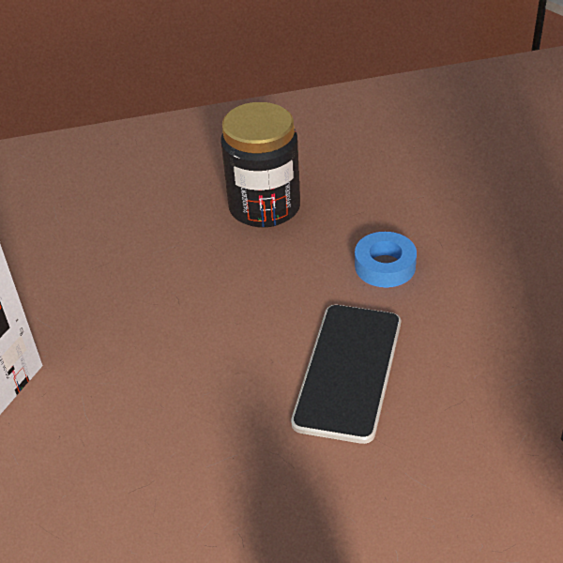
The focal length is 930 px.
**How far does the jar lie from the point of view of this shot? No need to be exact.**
90 cm

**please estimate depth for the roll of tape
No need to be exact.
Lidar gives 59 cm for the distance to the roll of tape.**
59 cm

